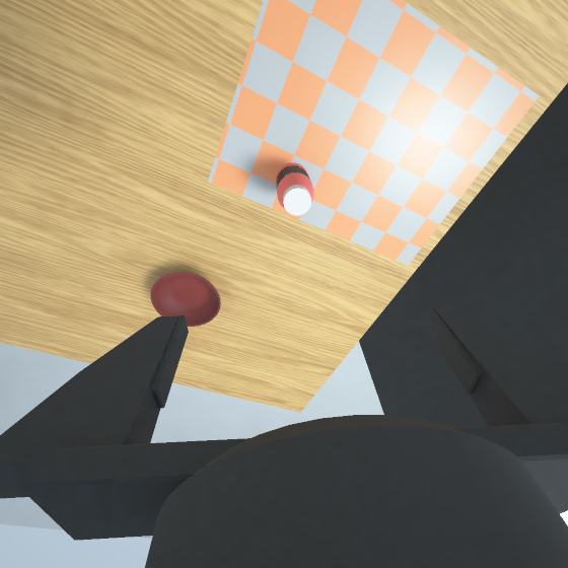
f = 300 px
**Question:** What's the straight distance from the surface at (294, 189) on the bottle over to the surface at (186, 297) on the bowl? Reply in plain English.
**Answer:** About 27.3 centimetres.

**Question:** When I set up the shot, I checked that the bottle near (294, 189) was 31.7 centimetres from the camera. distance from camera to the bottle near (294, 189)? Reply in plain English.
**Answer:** Using the given value, 31.7 centimetres.

